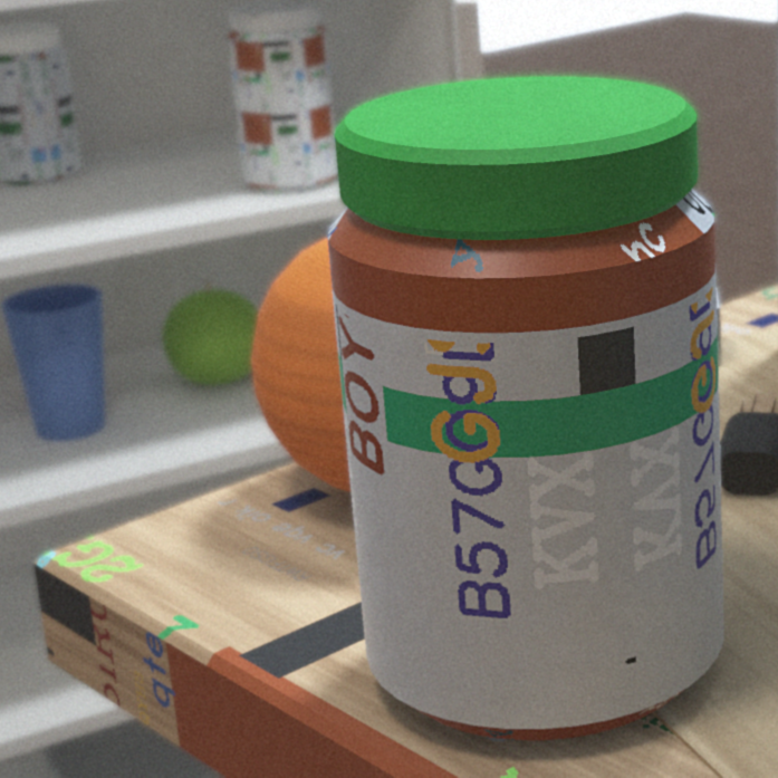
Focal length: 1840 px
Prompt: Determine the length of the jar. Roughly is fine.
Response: ~12 cm

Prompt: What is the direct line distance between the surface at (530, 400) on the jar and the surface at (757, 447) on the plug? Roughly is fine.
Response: ~13 cm

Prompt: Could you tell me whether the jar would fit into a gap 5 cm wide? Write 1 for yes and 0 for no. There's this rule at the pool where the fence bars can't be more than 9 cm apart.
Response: 0

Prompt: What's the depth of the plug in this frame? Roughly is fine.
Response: ~42 cm

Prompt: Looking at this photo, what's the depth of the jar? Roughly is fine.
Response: ~30 cm

